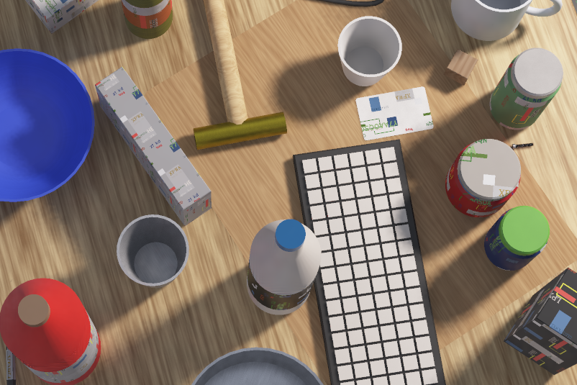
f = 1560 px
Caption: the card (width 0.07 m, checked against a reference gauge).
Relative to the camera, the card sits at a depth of 2.48 m.
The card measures 0.07 m across.
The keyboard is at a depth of 2.4 m.
